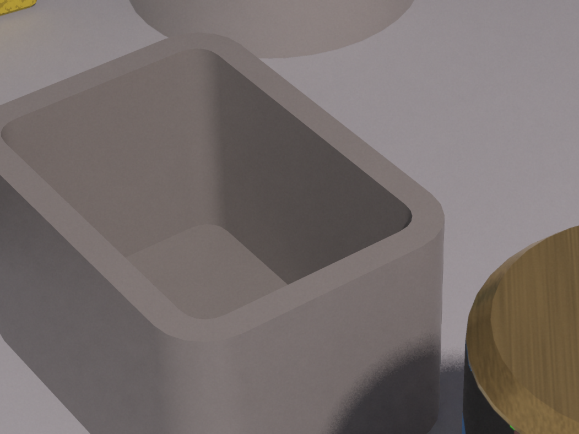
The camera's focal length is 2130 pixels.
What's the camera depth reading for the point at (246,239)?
0.56 metres
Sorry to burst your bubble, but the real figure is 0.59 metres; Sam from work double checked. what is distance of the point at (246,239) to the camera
0.59 metres
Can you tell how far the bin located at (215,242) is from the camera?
0.594 metres
